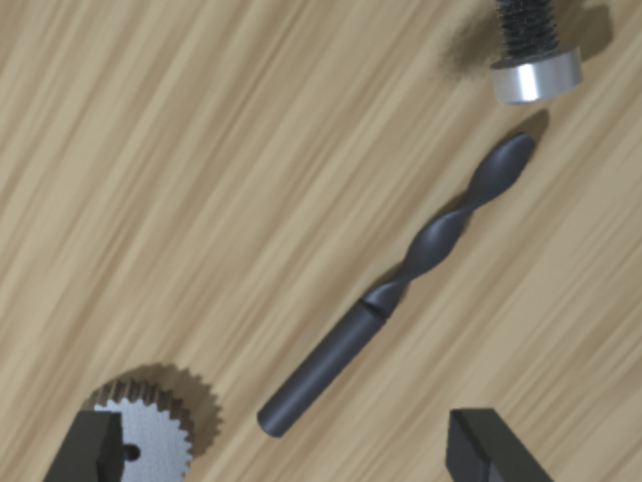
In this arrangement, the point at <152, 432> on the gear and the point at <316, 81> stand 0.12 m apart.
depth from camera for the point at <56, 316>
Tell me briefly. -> 0.205 m from the camera.
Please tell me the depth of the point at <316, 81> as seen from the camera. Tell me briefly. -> The depth is 0.191 m.
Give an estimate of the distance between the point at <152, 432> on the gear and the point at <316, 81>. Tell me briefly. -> According to the information above, 0.12 m.
